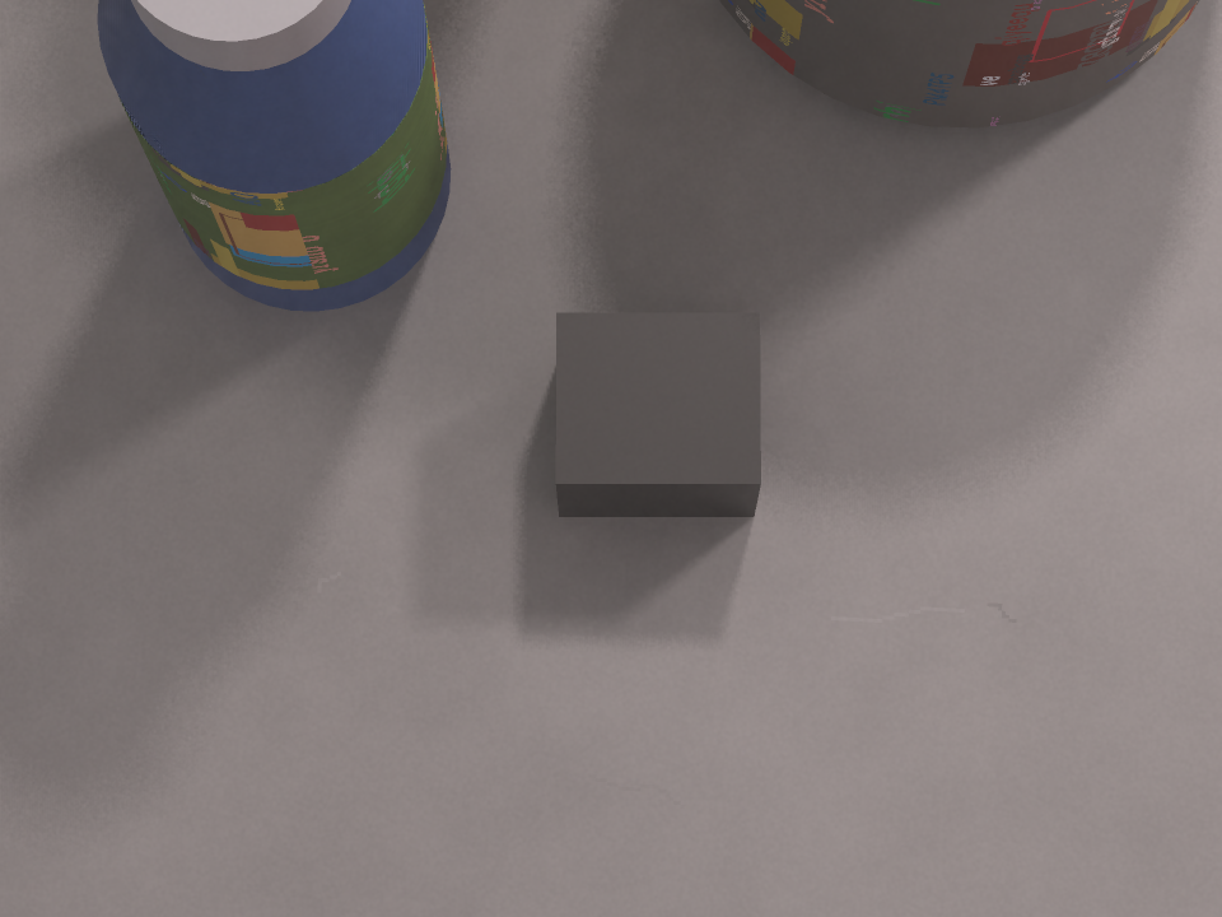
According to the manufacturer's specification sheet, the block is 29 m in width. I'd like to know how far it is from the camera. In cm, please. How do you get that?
29 m can't be right, so I'll go by the picture.
True span ≈ 2.9 cm
Edge pixels: (556, 415), (760, 415)
Apparent span = 760 - 556 = 204 px
Focal length ≈ 3790 px
Distance from the camera = focal length * true span / apparent span = 3790 * 2.9 / 204 = 53.9 cm
